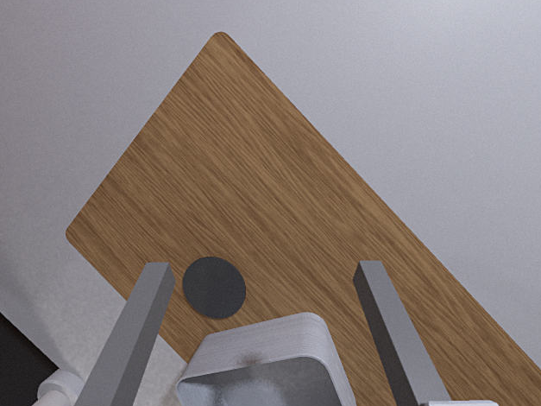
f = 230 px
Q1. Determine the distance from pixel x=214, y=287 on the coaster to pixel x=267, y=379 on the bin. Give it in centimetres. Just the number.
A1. 15.5

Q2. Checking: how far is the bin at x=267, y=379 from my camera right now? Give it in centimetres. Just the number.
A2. 33

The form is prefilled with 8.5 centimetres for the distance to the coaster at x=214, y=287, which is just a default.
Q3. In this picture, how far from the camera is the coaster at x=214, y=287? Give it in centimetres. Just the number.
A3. 31.6

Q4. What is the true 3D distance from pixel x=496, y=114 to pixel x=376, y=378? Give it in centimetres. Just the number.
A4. 33.2

